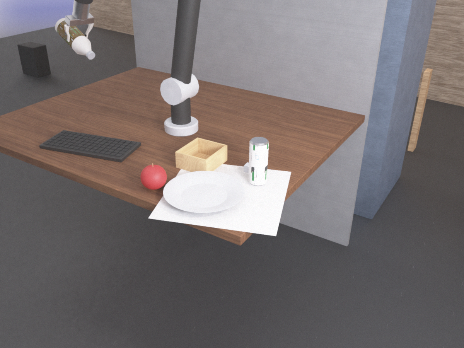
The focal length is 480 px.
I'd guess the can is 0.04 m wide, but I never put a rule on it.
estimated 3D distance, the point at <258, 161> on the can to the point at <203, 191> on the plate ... 0.17 m
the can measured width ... 0.05 m
